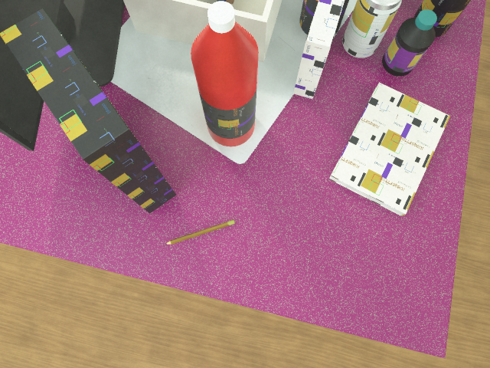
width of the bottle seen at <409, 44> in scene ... 6 centimeters
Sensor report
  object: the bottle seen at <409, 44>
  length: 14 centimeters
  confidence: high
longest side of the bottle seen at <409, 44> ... 14 centimeters
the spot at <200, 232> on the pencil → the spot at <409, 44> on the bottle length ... 49 centimeters
